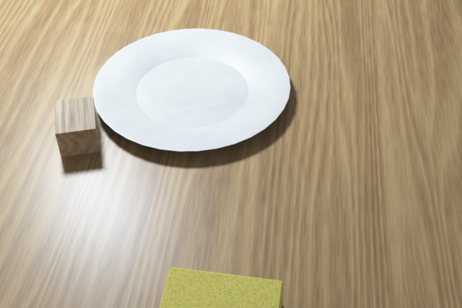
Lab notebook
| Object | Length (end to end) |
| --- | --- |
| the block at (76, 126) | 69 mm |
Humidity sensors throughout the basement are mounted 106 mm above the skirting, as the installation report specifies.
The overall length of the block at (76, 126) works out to 69 mm.
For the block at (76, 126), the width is 48 mm.
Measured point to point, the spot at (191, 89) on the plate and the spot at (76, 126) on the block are 168 mm apart.
